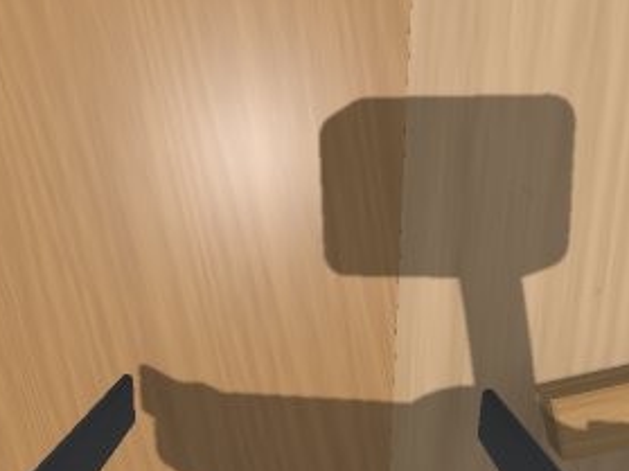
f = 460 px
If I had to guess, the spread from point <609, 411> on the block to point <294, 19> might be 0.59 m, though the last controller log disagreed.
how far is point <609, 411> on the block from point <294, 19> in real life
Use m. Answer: 0.132
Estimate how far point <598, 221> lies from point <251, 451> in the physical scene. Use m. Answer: 0.12
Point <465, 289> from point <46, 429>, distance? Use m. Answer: 0.139
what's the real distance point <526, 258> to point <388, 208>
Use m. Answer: 0.04
